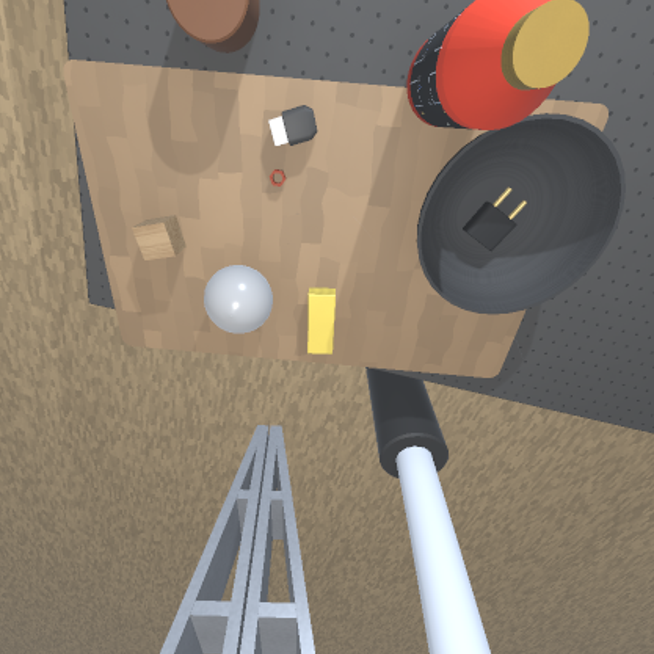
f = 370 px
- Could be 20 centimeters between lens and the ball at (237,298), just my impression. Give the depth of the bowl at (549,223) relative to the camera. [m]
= 0.35
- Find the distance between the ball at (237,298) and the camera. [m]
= 0.329
